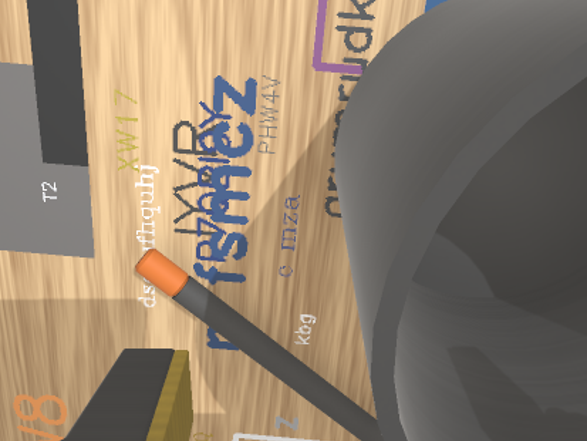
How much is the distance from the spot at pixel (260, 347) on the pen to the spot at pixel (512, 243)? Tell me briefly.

Around 3.2in.

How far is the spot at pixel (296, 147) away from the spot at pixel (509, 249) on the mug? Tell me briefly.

It's about 2.7in.

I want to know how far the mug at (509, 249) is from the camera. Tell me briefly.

About 6.2in from the camera.

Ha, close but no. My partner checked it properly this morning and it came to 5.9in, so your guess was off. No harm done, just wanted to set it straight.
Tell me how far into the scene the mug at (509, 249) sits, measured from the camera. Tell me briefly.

5.9in from the camera.

